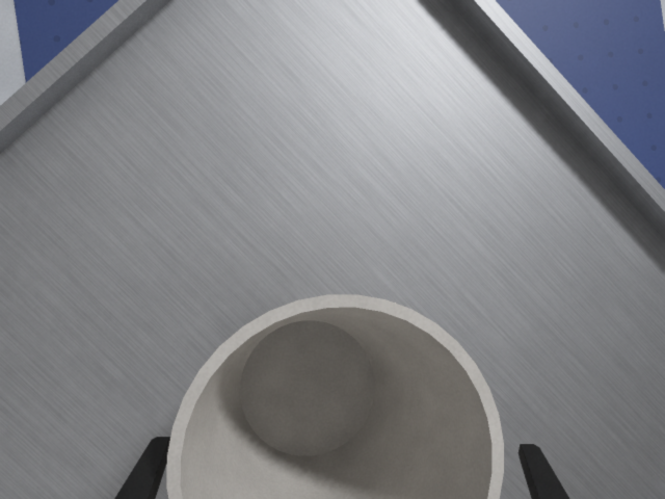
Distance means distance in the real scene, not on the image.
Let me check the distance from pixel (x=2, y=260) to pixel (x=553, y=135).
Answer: 213 mm
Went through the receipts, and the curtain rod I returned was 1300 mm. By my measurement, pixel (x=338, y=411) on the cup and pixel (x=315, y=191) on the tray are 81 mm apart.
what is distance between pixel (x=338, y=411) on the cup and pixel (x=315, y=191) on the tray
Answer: 81 mm
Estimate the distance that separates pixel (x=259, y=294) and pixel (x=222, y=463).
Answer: 66 mm
